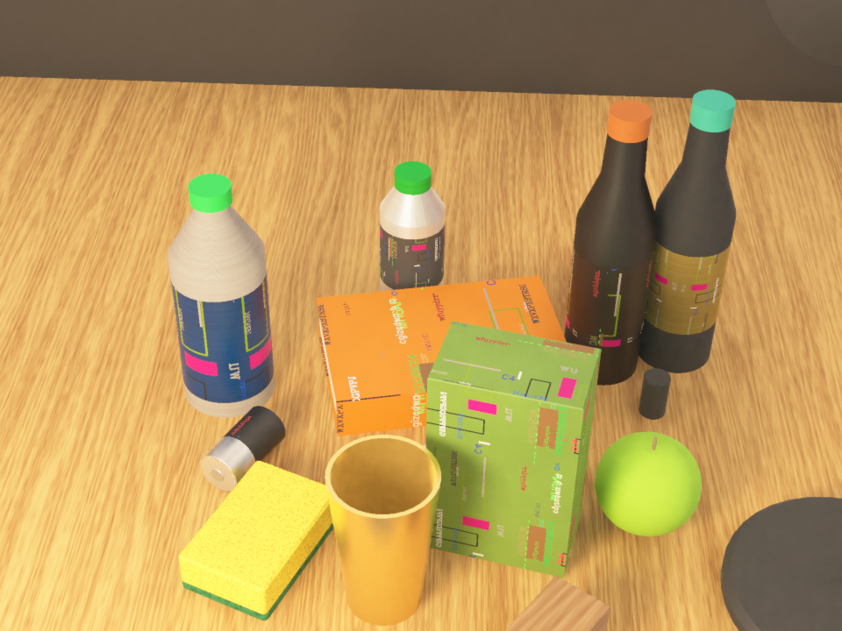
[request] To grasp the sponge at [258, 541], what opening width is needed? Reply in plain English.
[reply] 7.1 centimetres
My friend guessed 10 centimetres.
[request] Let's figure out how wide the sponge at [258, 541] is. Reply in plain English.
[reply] About 7.1 centimetres.
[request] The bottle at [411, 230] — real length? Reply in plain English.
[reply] Approximately 10.6 centimetres.
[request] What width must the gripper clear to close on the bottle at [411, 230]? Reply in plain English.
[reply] Roughly 5.2 centimetres.
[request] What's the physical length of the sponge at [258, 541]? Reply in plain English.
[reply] I'd say 10.5 centimetres.
